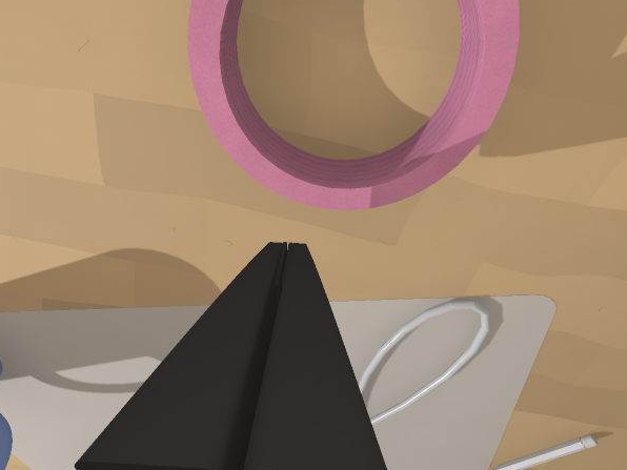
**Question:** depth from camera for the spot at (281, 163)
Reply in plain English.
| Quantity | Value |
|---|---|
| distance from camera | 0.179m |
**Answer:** The depth is 0.179m.

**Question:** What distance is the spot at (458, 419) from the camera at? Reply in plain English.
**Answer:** 0.361m.

